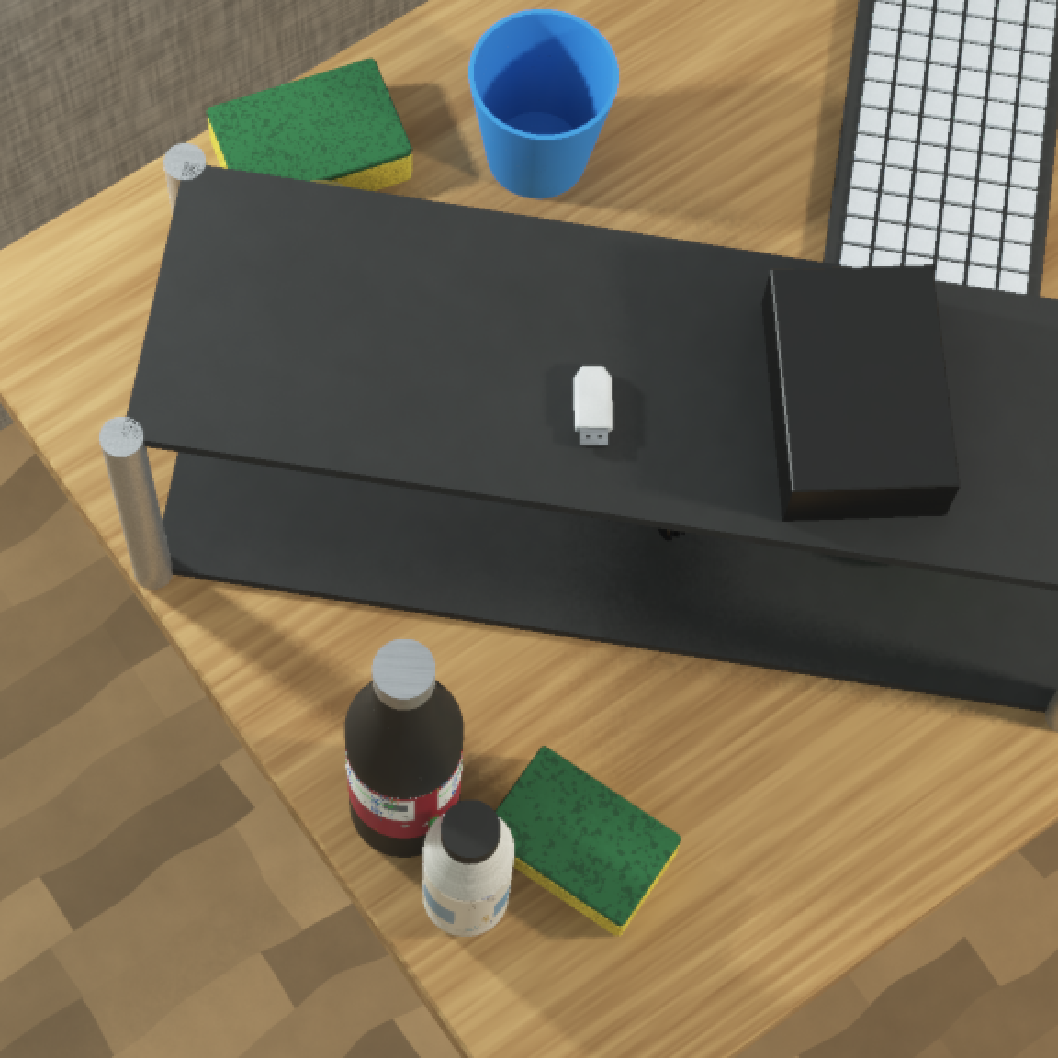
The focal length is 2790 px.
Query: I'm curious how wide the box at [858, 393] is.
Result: Roughly 0.09 meters.
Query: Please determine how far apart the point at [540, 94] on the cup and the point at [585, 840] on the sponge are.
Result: Roughly 0.46 meters.
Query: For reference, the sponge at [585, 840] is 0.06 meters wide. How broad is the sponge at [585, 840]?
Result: 0.06 meters.
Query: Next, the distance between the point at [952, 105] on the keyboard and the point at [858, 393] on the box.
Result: Roughly 0.36 meters.
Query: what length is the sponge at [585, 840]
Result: Roughly 0.09 meters.
